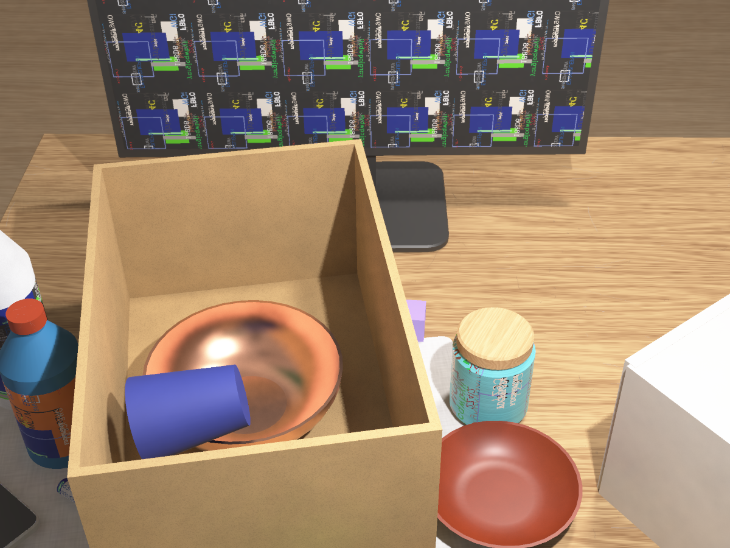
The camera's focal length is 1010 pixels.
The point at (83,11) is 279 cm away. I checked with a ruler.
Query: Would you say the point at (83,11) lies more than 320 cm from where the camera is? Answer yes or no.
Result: no
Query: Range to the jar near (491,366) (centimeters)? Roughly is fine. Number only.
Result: 74
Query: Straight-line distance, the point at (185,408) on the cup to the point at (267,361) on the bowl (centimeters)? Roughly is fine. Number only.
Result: 16
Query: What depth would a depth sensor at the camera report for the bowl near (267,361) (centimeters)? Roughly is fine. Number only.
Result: 83
